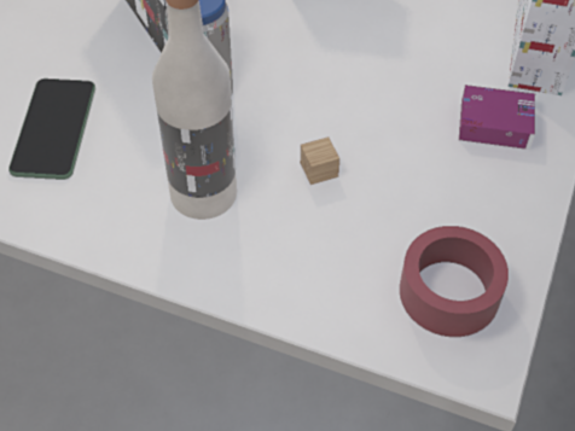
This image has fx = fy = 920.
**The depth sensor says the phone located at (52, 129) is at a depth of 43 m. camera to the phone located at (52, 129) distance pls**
43 m can't be right. It looks like about 43 inches.

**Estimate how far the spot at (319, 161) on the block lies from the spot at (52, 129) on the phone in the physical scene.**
12.7 inches

